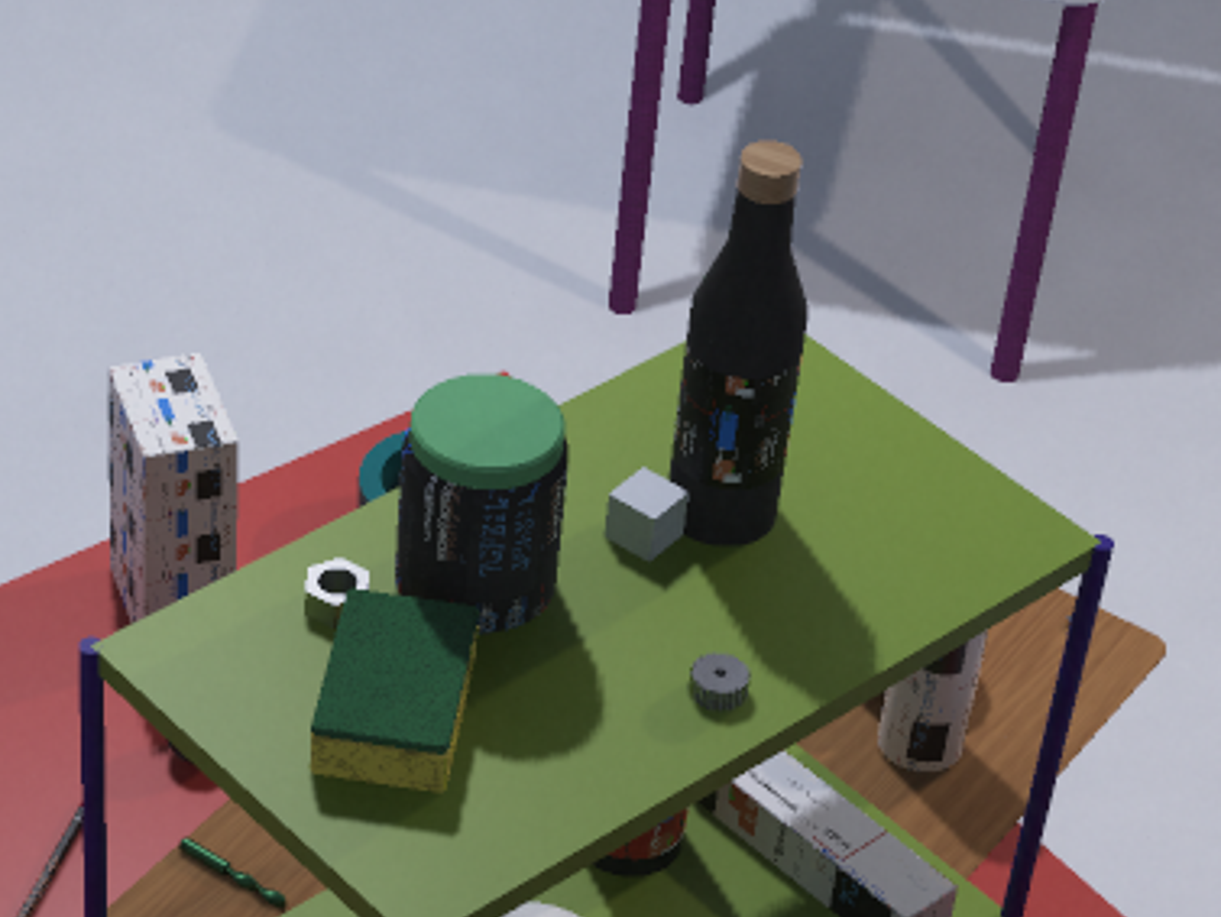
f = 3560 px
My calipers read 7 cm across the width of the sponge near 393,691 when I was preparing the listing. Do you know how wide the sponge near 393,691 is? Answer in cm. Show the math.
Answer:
Physical size ≈ 7.0 cm (from the question)
So the width is 7.0 cm.
